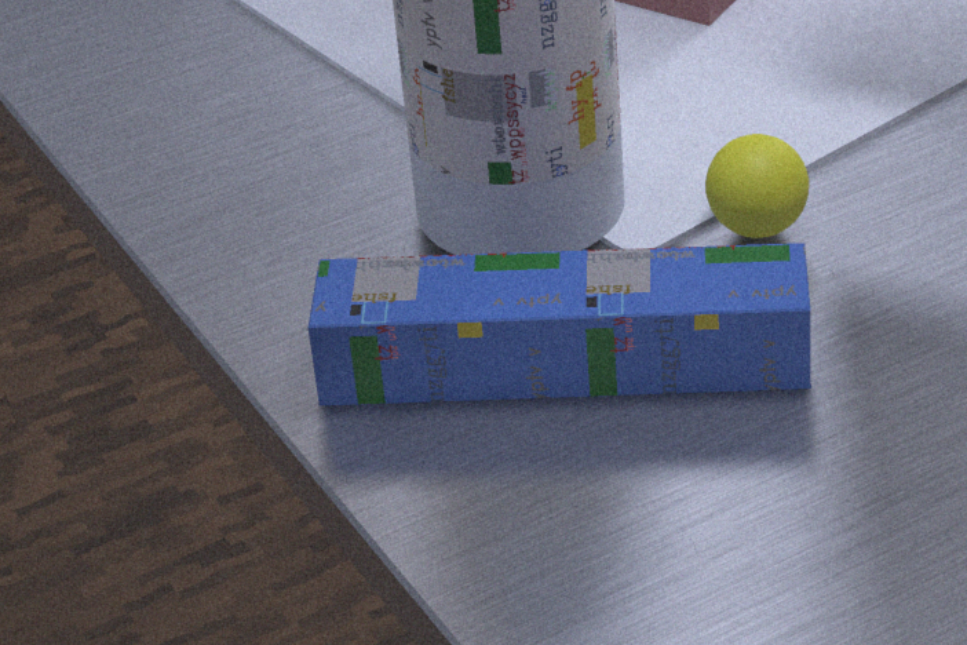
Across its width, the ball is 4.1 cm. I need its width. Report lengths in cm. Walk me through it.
Real size ≈ 4.1 cm (given)
No estimate is needed, so the answer is 4.1 cm.
